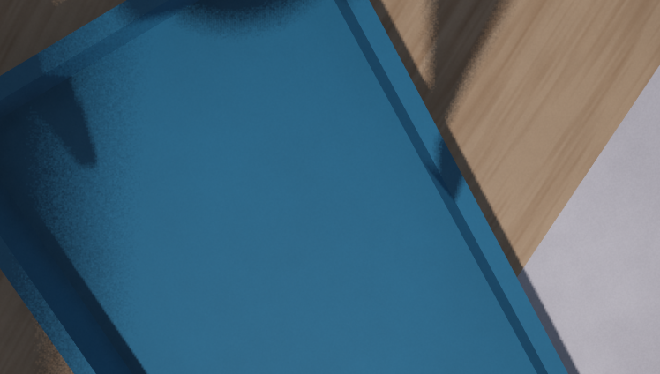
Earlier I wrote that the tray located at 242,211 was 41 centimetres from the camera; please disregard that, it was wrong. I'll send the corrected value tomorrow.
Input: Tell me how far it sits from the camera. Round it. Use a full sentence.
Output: Along the camera's viewing axis, the tray located at 242,211 is 21 centimetres out.
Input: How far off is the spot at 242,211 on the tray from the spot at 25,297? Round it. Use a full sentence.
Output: The Euclidean distance from the spot at 242,211 on the tray to the spot at 25,297 measures 8 centimetres.
